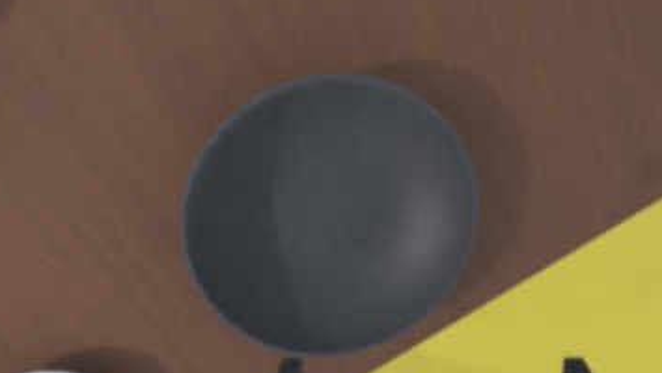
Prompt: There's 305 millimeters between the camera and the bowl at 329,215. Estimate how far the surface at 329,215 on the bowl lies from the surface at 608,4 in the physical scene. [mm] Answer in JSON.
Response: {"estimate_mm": 220}

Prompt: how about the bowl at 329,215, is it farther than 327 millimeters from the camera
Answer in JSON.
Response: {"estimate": false}

